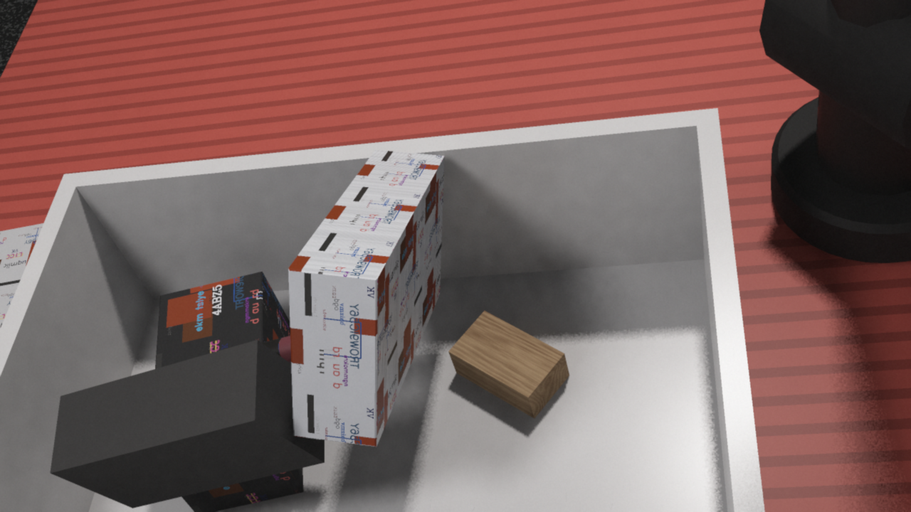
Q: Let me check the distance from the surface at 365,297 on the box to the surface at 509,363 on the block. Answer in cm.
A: 17.6
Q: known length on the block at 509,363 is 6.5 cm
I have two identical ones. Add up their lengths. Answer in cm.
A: 13
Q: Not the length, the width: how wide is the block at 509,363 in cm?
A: 4
